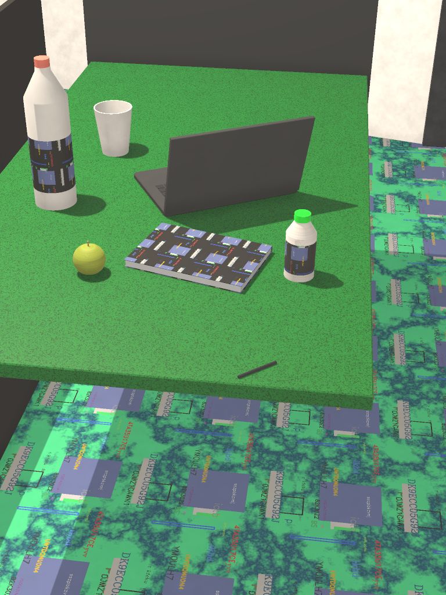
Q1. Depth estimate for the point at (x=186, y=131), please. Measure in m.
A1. 2.23 m

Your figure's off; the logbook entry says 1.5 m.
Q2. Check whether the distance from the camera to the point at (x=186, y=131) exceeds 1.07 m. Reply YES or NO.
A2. YES

